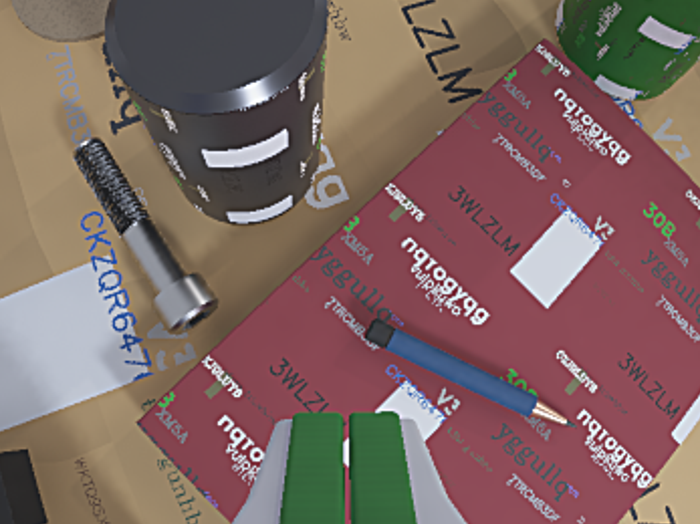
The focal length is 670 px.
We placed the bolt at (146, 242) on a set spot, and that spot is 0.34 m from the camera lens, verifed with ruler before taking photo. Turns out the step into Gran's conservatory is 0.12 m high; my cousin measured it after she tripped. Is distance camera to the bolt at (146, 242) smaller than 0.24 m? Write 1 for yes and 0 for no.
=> 0
